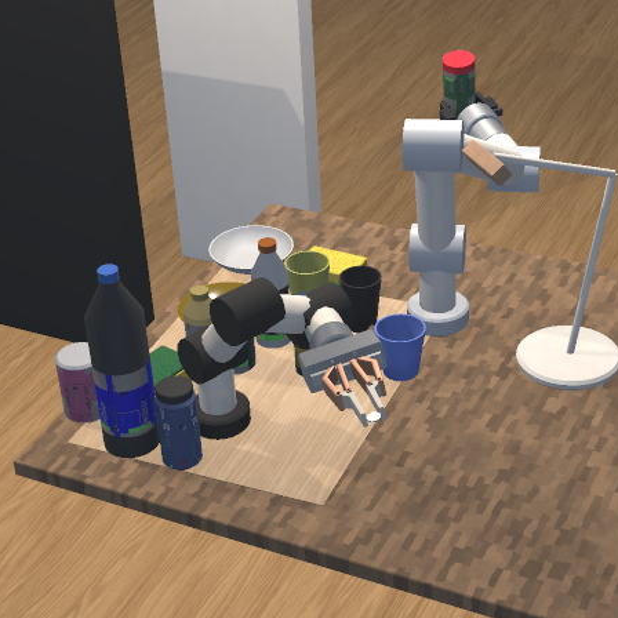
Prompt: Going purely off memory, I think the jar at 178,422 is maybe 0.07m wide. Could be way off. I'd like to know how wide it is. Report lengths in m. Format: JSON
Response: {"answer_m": 0.06}

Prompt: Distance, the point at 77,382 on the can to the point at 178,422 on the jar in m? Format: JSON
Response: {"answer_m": 0.21}

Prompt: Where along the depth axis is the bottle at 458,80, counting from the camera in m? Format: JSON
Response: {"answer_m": 2.7}

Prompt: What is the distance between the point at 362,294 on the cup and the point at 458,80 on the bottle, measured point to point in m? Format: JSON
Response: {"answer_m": 0.5}

